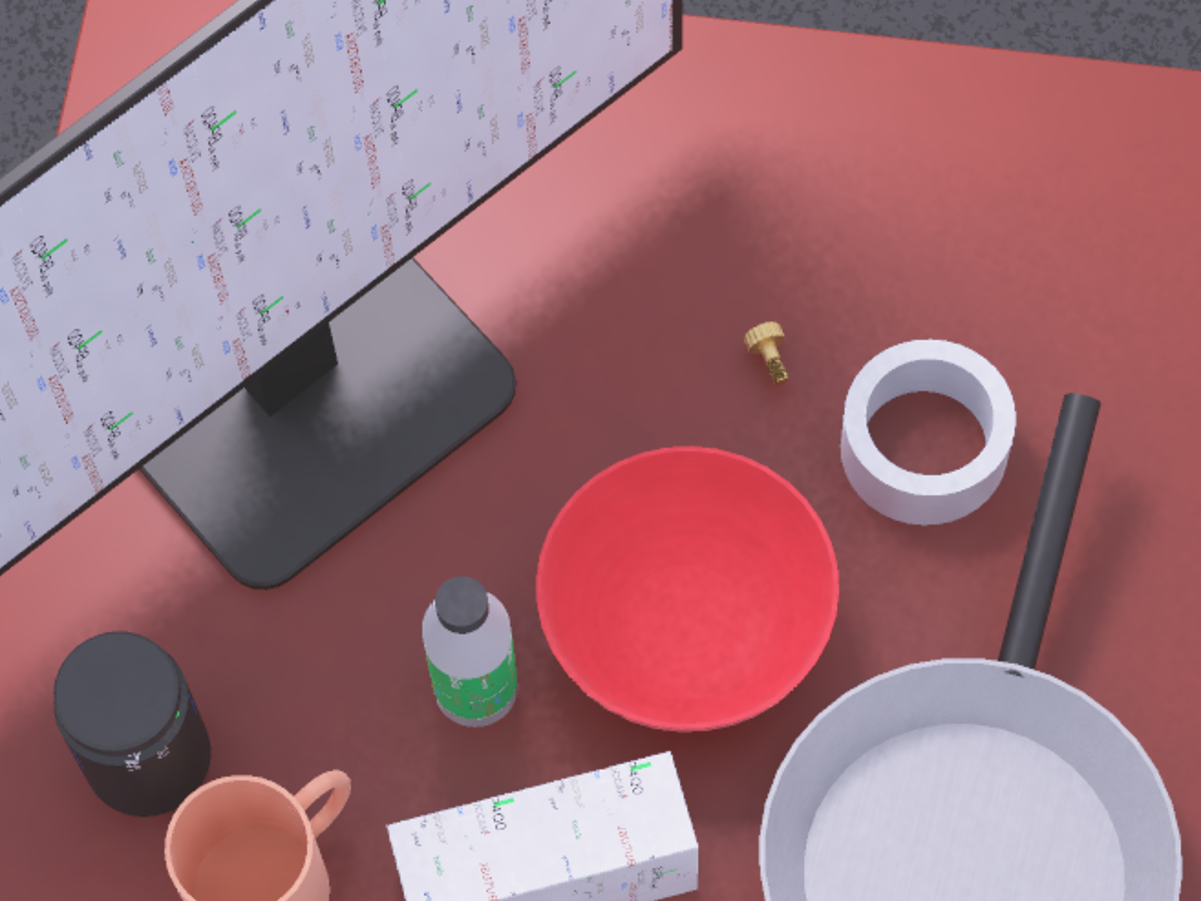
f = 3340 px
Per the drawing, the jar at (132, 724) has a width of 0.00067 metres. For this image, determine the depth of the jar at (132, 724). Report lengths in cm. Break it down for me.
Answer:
0.00067 metres can't be right, so I'll go by the picture.
Actual size: about 7.7 cm
Edge pixels: (71, 754), (190, 694)
Size in pixels = sqrt((190 - 71)^2 + (754 - 694)^2) = 133 px
Distance = focal length * actual size / size in pixels = 3340 * 7.7 / 133 = 193.4 cm
